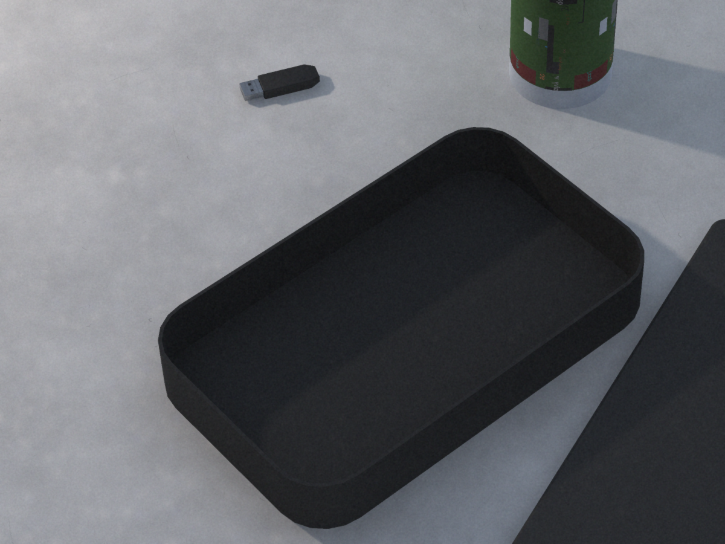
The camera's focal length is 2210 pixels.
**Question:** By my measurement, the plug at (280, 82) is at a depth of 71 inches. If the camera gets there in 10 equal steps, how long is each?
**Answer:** 7.1 inches.

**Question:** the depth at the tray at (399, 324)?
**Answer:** 64.6 inches.

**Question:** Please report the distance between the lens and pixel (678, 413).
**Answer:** 61.5 inches.

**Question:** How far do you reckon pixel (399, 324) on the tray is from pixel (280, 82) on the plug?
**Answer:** 10.7 inches.

